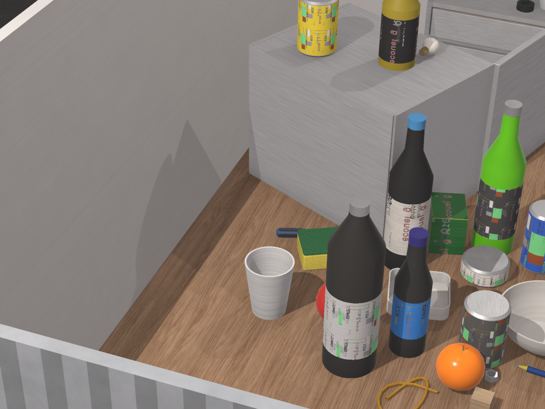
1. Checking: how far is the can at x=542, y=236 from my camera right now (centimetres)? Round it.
196 centimeters
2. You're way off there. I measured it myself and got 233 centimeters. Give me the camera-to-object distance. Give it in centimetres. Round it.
233 centimeters
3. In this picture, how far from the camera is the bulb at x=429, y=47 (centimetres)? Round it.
245 centimeters
